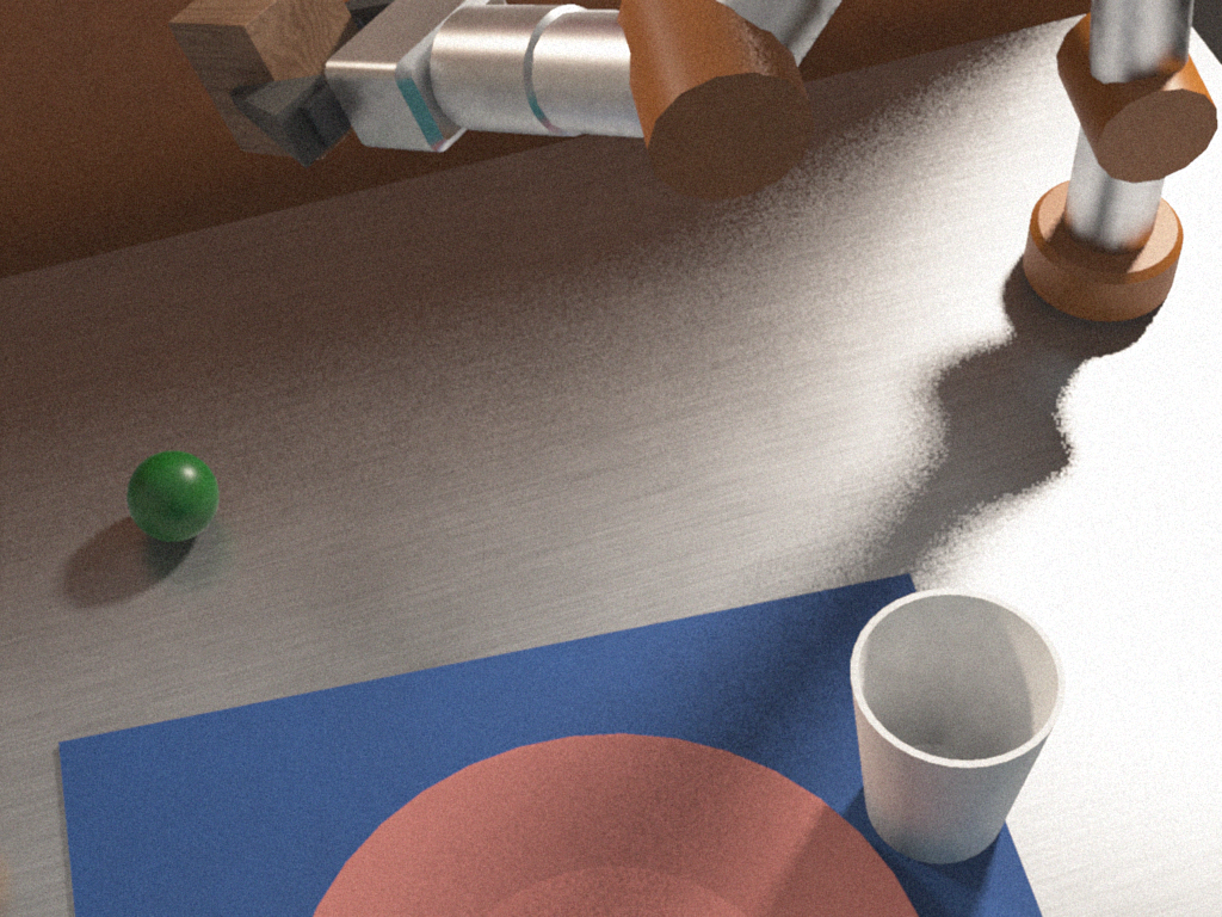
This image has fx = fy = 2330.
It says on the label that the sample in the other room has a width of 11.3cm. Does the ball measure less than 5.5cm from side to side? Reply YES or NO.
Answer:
YES
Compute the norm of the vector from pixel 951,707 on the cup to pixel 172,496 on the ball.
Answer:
36.7cm
